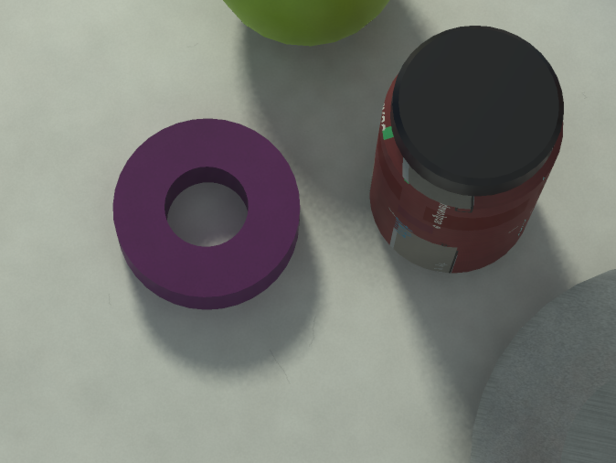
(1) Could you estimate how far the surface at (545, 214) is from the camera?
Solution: 71.3 centimeters
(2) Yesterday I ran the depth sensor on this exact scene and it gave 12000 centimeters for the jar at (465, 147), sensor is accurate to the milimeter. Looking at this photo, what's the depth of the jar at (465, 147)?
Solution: Roughly 60.8 centimeters. The 12000 centimeters figure must have the wrong number or unit.
